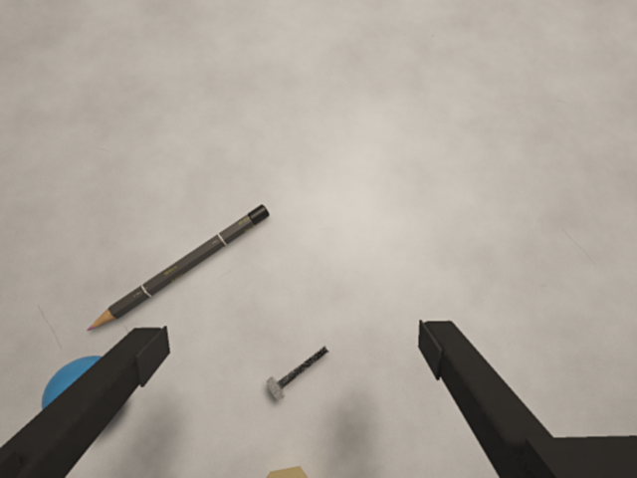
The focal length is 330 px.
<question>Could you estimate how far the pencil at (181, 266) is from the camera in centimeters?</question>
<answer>21.9 centimetres</answer>
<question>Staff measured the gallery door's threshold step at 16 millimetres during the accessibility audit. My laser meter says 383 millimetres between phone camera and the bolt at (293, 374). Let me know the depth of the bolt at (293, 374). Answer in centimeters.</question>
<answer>38.3 centimetres</answer>
